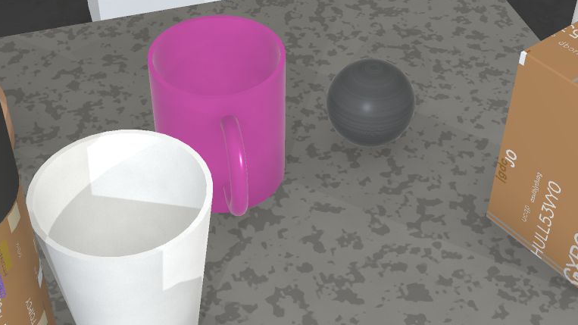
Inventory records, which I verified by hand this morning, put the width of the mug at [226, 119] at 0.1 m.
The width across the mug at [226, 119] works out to 0.1 m.
